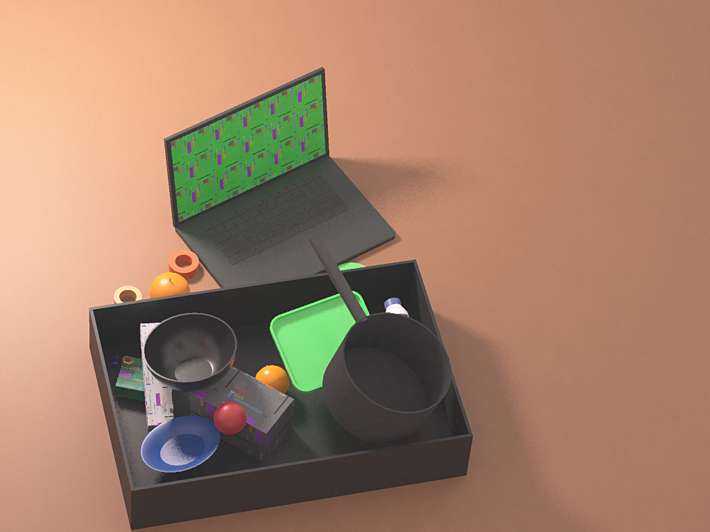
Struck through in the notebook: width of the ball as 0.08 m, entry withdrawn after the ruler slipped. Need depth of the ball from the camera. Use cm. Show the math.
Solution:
Physical size ≈ 5.5 cm
Edge pixels: (213, 418), (245, 418)
Size in the image = 245 - 213 = 32 px
Focal length ≈ 2830 px
Distance = focal length * physical size / size in the image = 2830 * 5.5 / 32 = 486.4 cm
